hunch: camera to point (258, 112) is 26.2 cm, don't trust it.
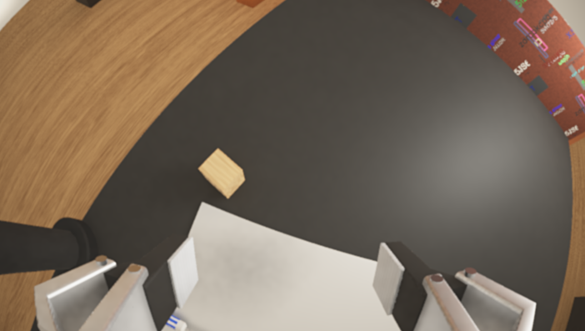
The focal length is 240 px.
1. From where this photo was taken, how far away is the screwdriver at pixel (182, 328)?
22.1 cm
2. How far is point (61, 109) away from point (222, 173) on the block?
158.9 cm
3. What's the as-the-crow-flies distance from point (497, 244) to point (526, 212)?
13.8 cm
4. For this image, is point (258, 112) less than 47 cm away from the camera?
yes
